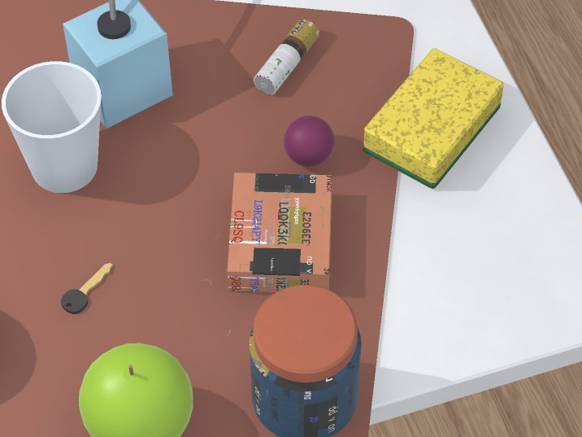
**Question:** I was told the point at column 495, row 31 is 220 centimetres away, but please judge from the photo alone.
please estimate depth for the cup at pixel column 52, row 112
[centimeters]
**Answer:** About 124.3 centimetres.

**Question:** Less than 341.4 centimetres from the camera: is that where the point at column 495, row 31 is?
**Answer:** Yes.

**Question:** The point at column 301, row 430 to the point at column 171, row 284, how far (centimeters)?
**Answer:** About 16.7 centimetres.

